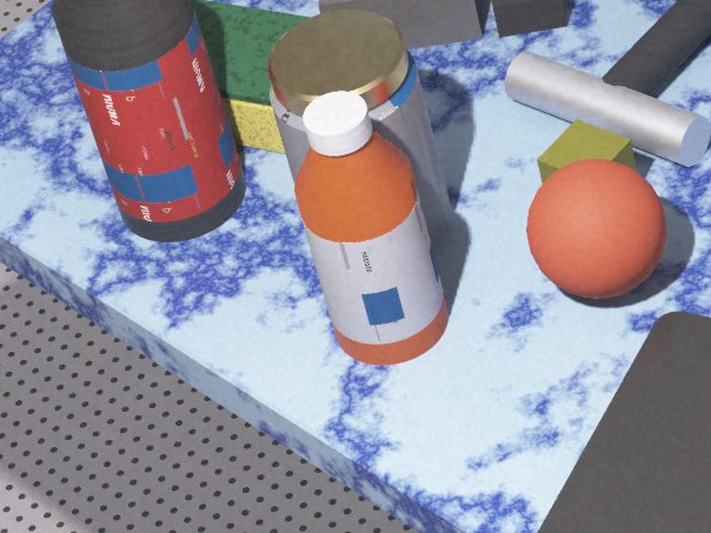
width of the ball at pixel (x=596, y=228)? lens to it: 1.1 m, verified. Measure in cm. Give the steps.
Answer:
Depth ≈ 110.0 cm, as given
Edge pixels: (537, 264), (656, 193)
Span in the image = √((656 - 537)² + (264 - 193)²) = 139 px
Focal length ≈ 2990 px
Physical span = depth · span in the image / focal length = 110.0 · 139 / 2990 = 5.1 cm
